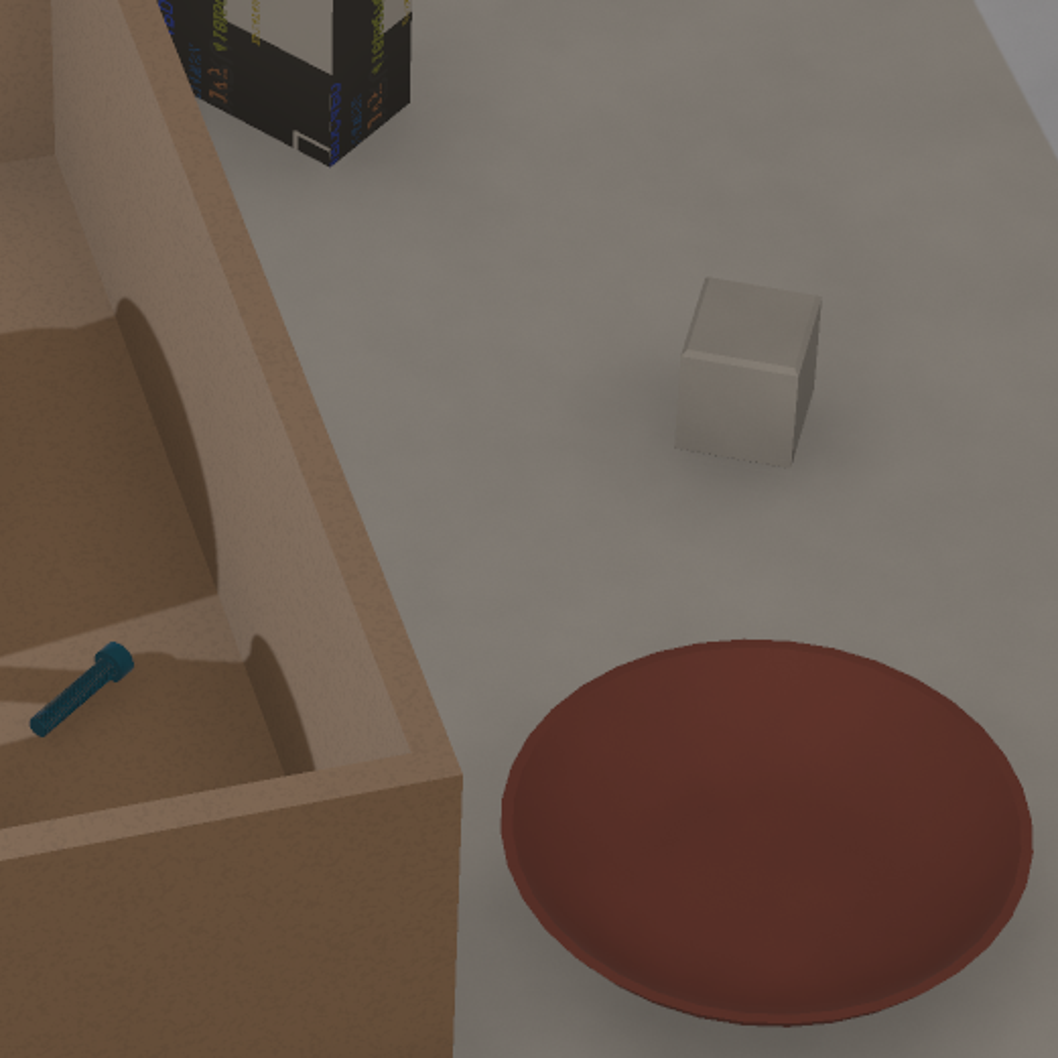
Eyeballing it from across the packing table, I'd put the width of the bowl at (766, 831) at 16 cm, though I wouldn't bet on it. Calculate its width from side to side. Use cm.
13 cm.
